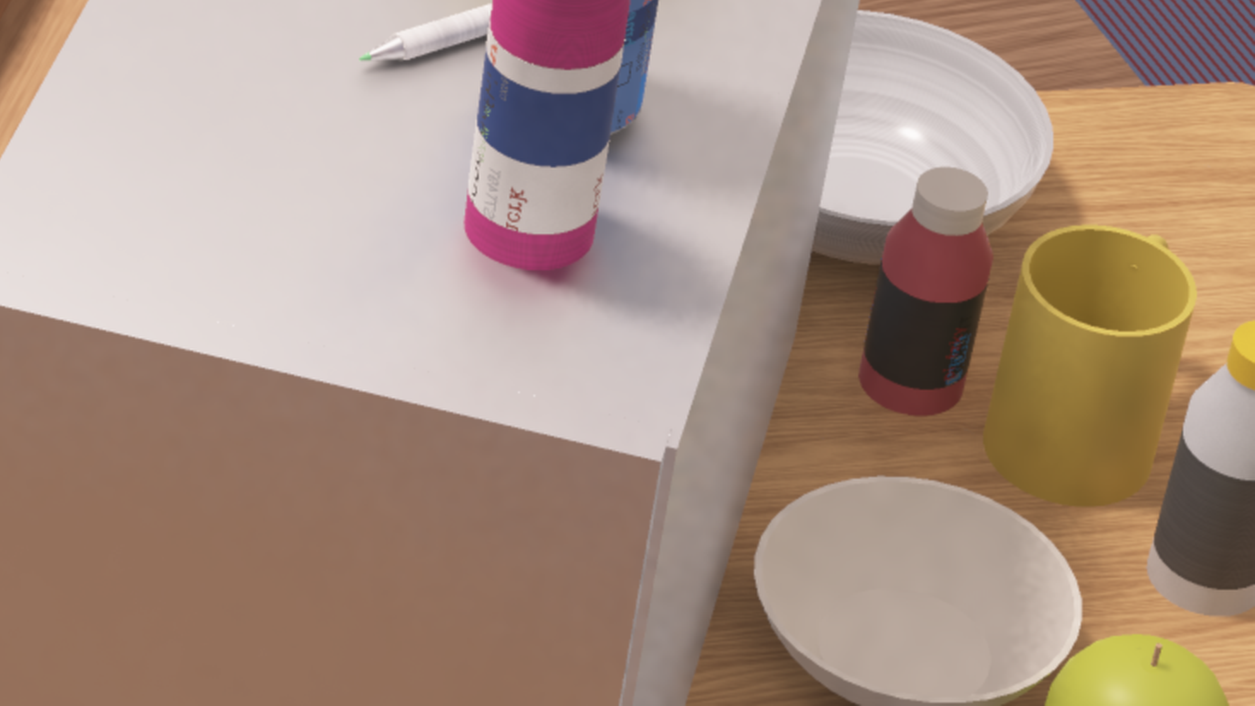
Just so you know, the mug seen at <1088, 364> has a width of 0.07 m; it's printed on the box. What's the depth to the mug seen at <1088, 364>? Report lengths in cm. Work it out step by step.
Real size ≈ 7.0 cm, as given
Endpoints: (1004, 346), (1171, 384)
Size in the image = sqrt((1171 - 1004)^2 + (384 - 346)^2) = 171 px
Focal length ≈ 4460 px
Depth = focal length * real size / size in the image = 4460 * 7.0 / 171 = 182.6 cm
